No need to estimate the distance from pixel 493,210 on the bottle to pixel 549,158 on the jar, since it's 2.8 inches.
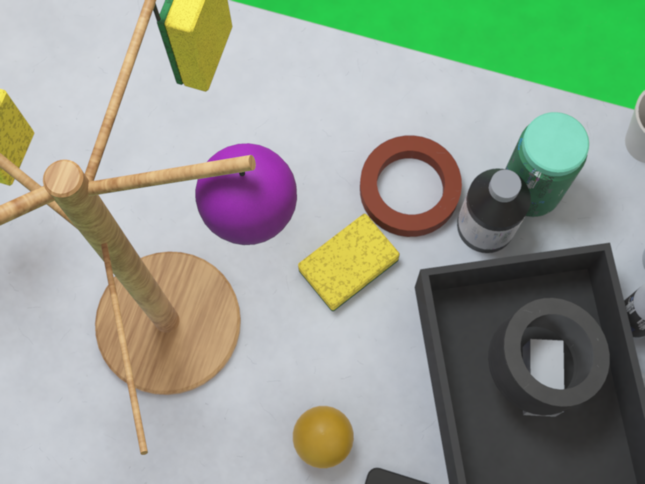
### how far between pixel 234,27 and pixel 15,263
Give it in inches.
13.9 inches.

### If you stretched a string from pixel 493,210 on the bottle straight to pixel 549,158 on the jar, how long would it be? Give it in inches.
2.8 inches.

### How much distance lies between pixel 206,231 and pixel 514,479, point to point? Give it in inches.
15.9 inches.

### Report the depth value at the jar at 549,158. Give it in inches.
36.5 inches.

